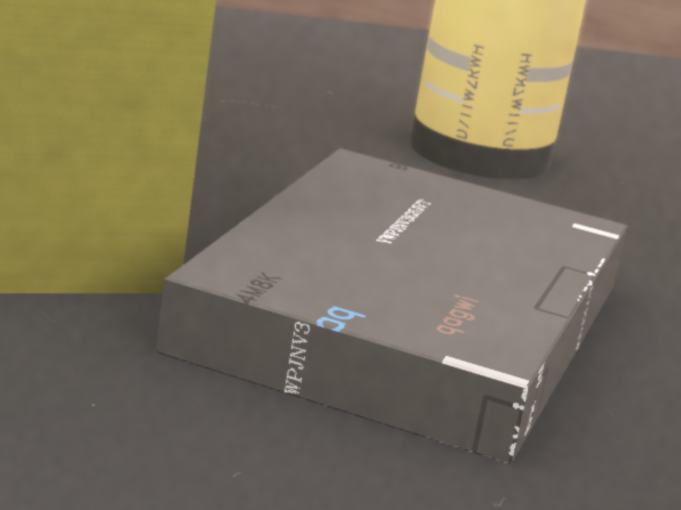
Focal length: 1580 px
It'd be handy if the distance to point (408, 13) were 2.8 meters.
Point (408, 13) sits 3.195 meters from the camera.
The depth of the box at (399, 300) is 0.515 meters.
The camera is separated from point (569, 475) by 0.482 meters.
